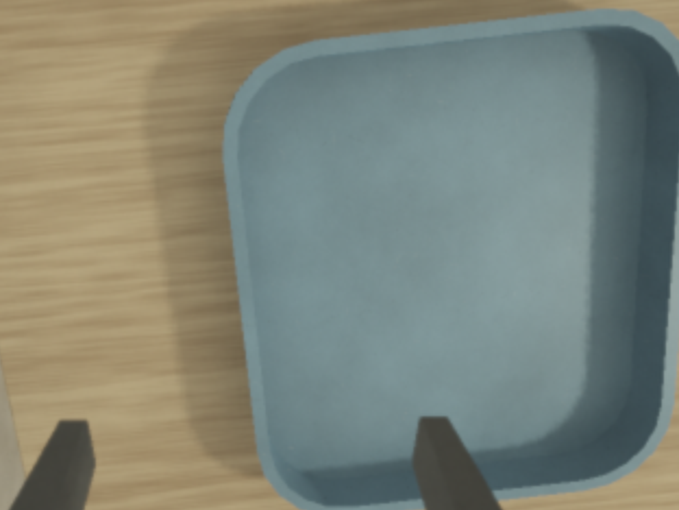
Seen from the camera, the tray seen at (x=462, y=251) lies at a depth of 260 mm.
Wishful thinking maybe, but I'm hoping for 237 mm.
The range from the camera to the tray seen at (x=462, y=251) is 260 mm.
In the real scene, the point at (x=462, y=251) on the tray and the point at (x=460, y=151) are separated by 42 mm, point to point.
